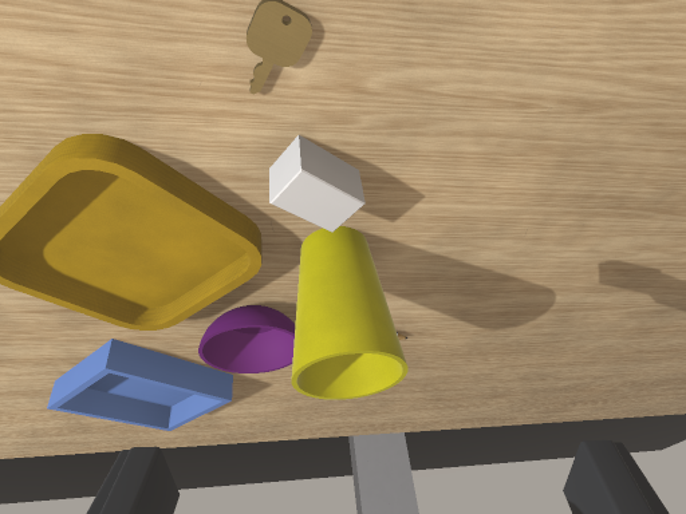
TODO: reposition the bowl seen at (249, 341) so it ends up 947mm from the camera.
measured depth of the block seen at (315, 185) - 228mm
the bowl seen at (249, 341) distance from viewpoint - 389mm
